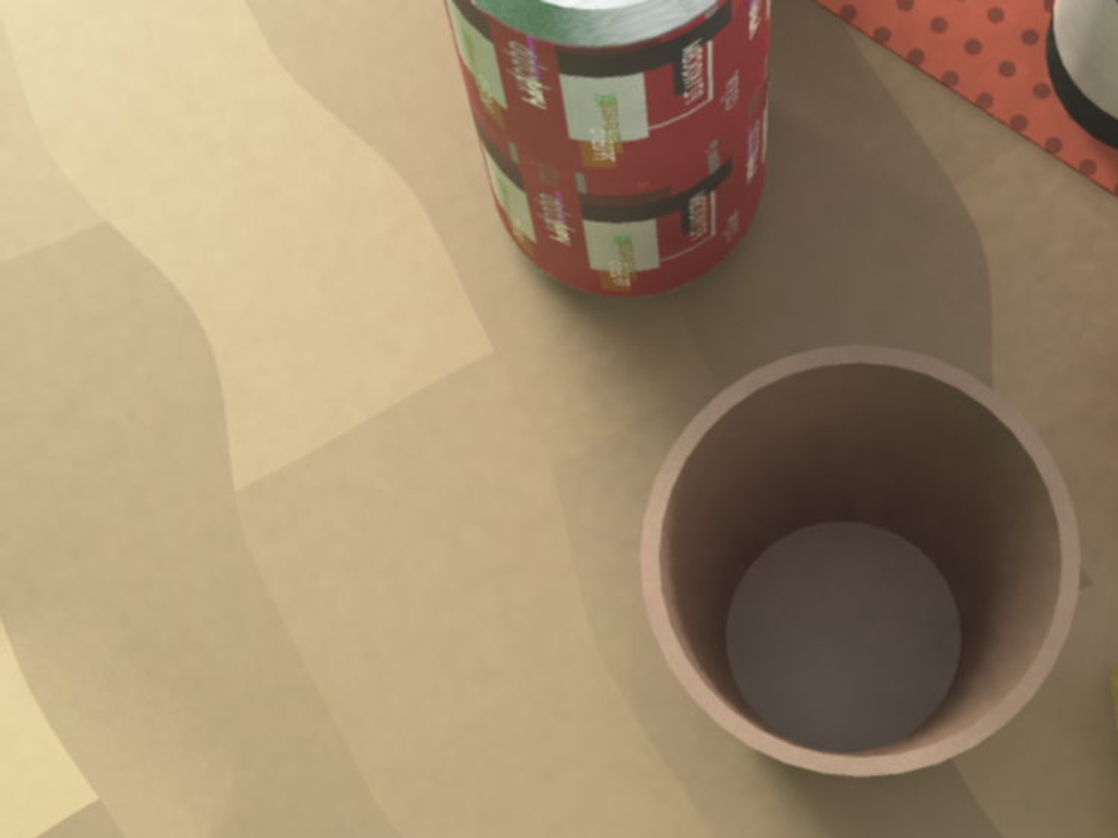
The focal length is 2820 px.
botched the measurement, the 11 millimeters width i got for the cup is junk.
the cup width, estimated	71 millimeters.
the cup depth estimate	529 millimeters.
